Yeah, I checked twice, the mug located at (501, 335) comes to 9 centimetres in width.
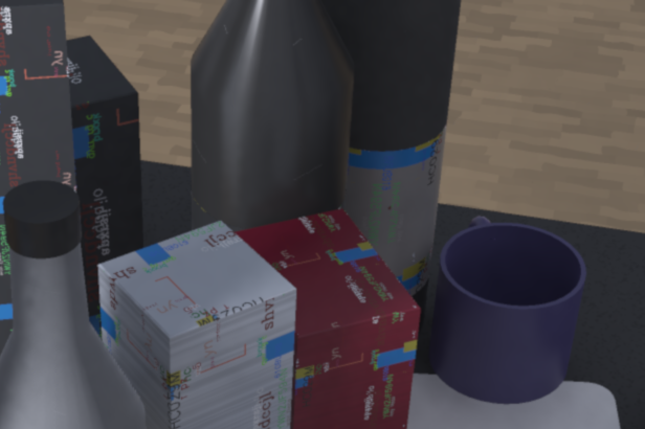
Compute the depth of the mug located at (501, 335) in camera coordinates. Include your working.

Real size = 9.0 cm (from the question)
Opposite edges: (436, 299), (575, 327)
Size in the image = sqrt((575 - 436)^2 + (327 - 299)^2) = 142 px
Focal length ≈ 1570 px
Depth = focal length * real size / size in the image = 1570 * 9.0 / 142 = 99.5 cm
